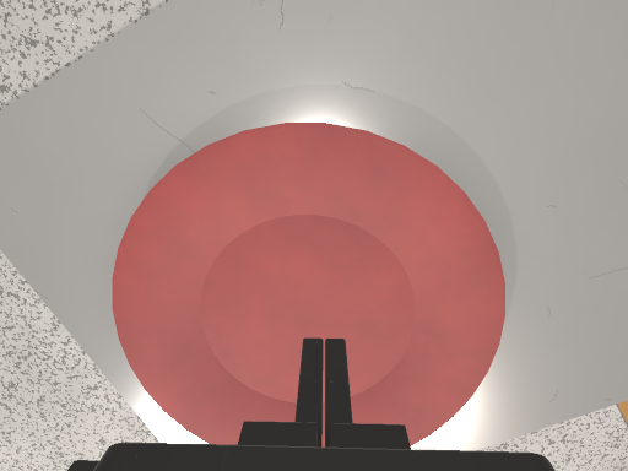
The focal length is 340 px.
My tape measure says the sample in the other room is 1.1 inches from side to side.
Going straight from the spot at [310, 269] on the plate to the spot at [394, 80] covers 4.8 inches.
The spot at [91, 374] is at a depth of 10.2 inches.
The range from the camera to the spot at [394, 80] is 7.4 inches.
